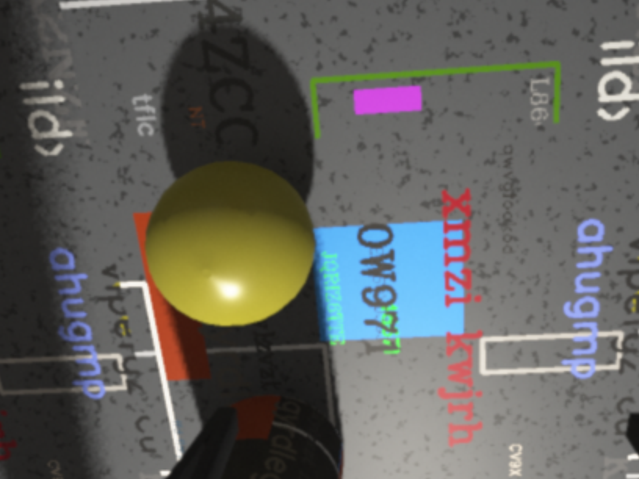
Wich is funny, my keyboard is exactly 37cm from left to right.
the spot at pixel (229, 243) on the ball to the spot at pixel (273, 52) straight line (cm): 9.2
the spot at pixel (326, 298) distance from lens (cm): 25.7
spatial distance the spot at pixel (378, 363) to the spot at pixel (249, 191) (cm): 12.3
